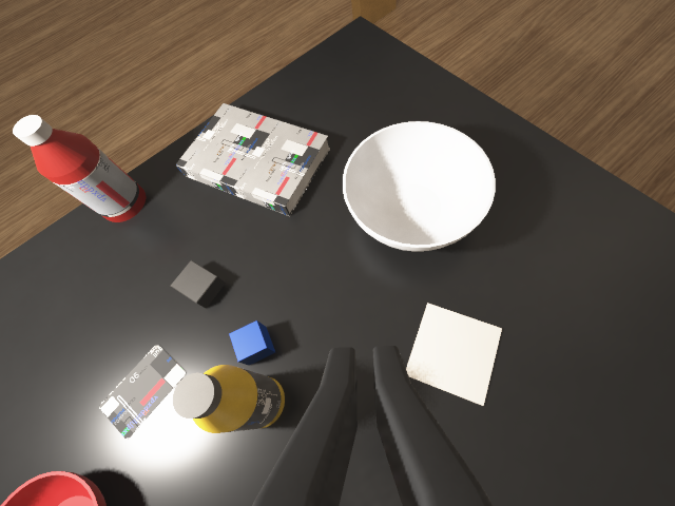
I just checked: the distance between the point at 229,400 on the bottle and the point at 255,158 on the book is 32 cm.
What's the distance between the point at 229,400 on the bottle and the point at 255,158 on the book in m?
0.32 m

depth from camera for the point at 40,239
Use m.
0.512 m

